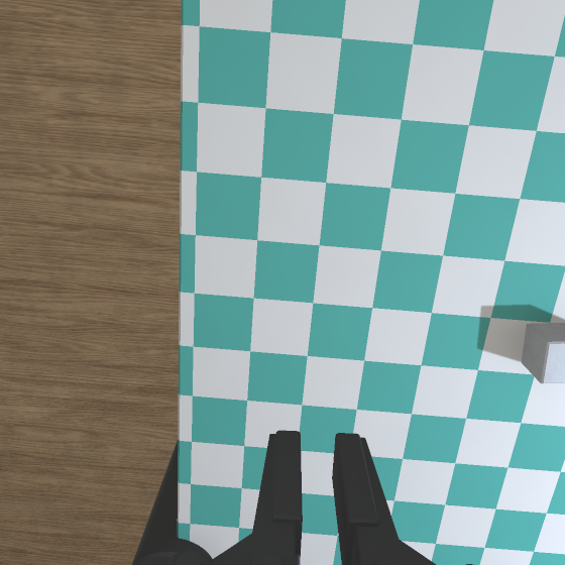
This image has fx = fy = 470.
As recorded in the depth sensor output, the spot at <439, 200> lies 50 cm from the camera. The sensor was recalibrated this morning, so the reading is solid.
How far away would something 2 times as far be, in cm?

100 centimeters

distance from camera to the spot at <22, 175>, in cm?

roughly 167.3 centimeters

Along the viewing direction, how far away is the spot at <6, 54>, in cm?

roughly 154.6 centimeters

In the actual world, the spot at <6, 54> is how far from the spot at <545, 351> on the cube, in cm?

roughly 178.2 centimeters

